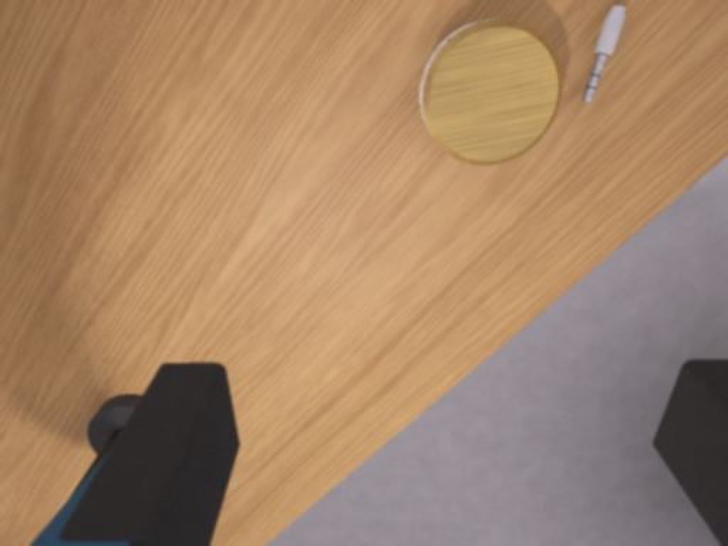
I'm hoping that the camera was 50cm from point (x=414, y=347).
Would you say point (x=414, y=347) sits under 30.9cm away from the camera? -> Nope.
